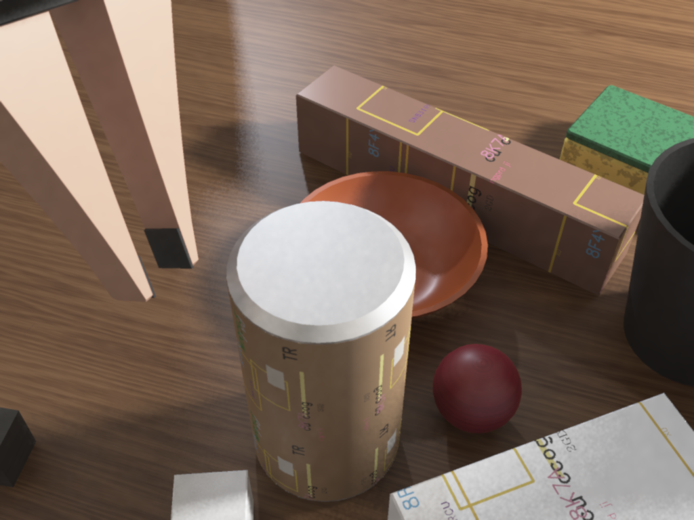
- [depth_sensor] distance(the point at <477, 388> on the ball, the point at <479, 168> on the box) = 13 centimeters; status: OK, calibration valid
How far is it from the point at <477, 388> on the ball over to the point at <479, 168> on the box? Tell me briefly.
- No need to estimate: it's 13 centimeters.
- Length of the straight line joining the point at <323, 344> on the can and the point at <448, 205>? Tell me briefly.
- 19.3 centimeters
